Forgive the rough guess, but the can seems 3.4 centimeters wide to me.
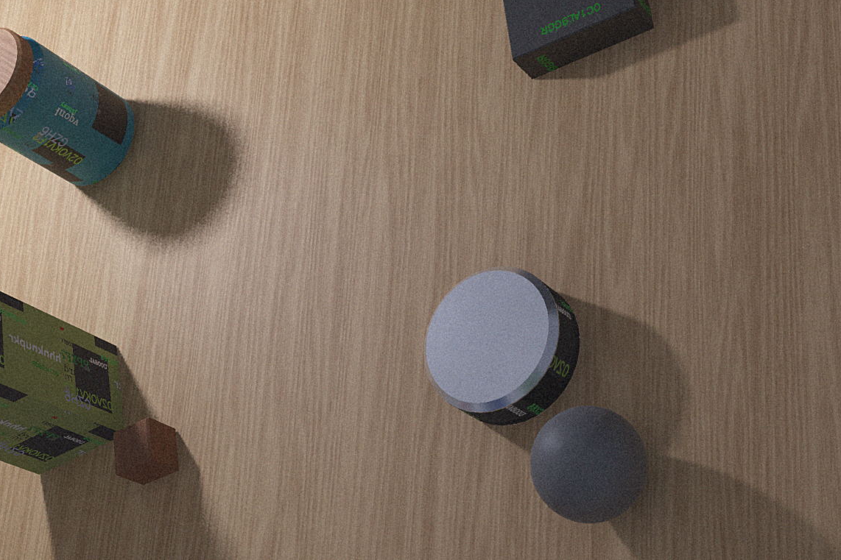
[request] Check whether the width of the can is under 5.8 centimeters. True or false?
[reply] False
